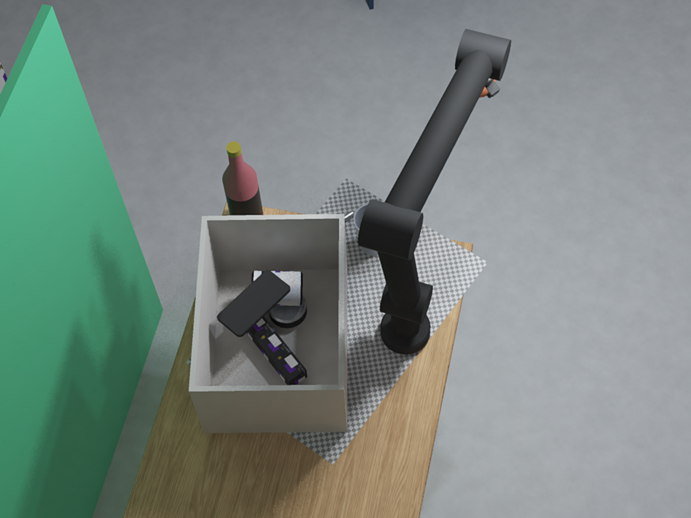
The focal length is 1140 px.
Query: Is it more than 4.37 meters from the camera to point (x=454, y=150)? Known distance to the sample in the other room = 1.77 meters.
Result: No.
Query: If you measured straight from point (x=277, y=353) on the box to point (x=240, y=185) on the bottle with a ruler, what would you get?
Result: My estimate is 0.37 meters.
